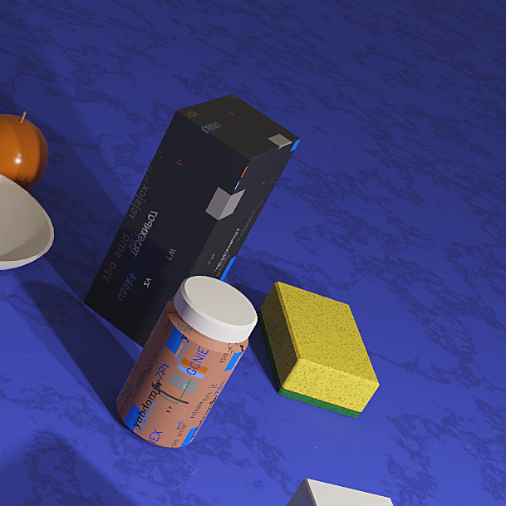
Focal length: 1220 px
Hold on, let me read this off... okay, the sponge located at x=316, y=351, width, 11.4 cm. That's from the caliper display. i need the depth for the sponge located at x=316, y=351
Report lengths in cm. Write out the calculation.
True size ≈ 11.4 cm, as given
Edges: (261, 332), (372, 369)
Size in the image = sqrt((372 - 261)^2 + (369 - 332)^2) = 117 px
Depth = focal length * true size / size in the image = 1220 * 11.4 / 117 = 118.9 cm
